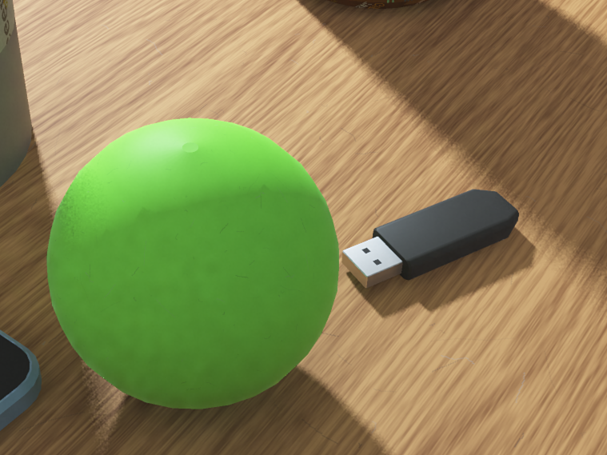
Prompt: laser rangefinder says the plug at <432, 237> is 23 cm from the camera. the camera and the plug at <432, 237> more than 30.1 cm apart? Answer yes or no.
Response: no

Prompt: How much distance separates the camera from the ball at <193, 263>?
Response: 16.8 cm

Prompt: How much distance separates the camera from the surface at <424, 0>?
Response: 31 cm

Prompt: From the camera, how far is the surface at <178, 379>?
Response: 17.6 cm

